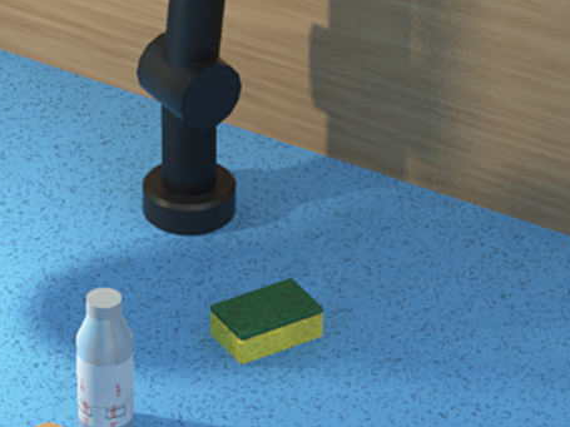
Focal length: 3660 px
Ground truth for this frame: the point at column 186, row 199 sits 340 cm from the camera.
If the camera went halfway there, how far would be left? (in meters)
Going by the figure you gave, it's 1.7 meters.
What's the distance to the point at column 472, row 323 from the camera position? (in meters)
Depth: 3.3 meters.
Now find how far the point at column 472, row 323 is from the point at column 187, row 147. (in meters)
It comes to 0.31 meters.
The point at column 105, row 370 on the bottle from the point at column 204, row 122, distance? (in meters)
Straight line: 0.33 meters.
